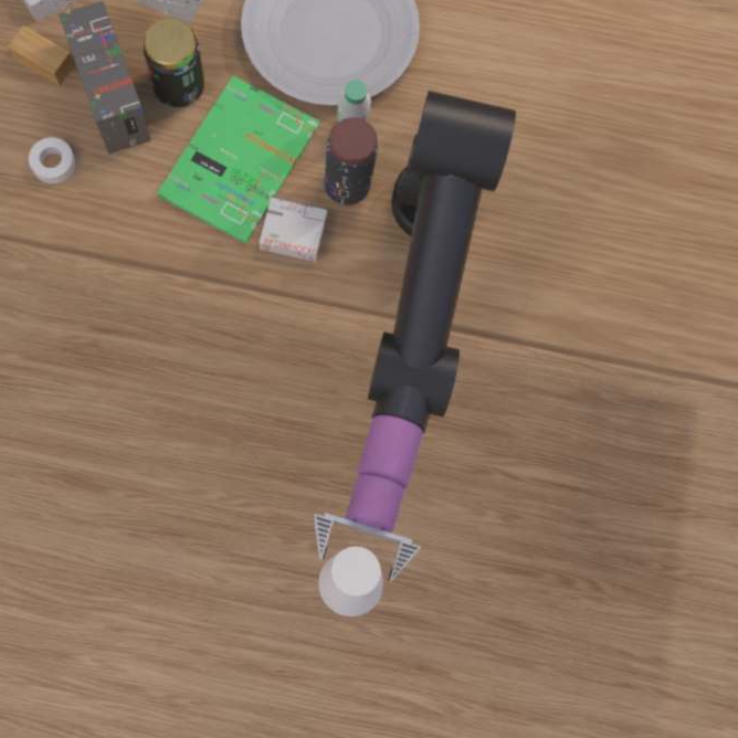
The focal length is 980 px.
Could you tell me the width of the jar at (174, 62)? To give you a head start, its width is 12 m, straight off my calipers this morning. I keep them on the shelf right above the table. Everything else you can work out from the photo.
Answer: 12 m can't be right. It looks like about 0.07 m.
